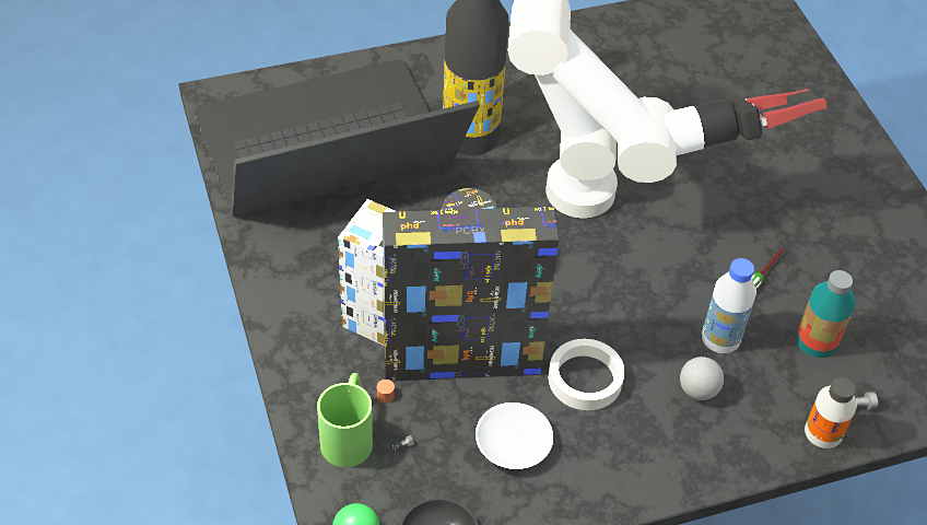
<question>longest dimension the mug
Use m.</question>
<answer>0.11</answer>
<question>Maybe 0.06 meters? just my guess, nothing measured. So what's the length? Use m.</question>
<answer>0.11</answer>
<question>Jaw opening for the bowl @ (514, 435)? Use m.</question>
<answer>0.1</answer>
